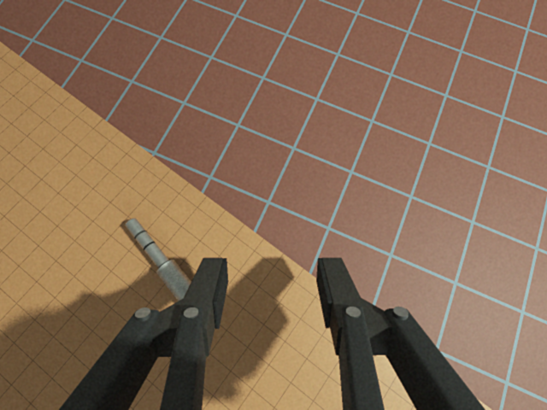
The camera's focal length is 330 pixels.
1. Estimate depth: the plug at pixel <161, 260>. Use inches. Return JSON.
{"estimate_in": 6.3}
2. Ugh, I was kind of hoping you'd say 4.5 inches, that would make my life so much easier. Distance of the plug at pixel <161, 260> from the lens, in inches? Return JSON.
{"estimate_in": 6.3}
